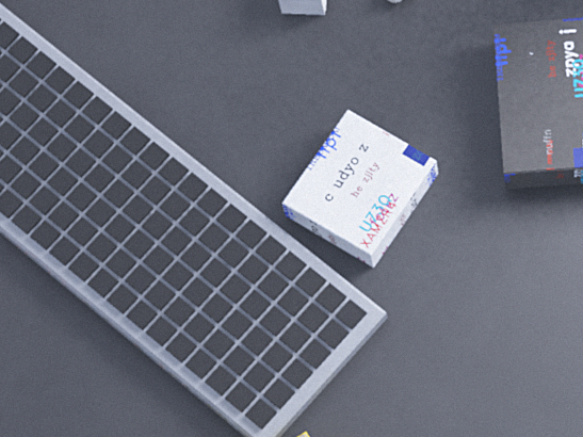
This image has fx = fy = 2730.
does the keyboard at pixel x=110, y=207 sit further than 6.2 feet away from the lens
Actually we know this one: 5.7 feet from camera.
no
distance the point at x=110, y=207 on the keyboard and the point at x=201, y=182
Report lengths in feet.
0.2
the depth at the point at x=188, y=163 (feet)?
5.7
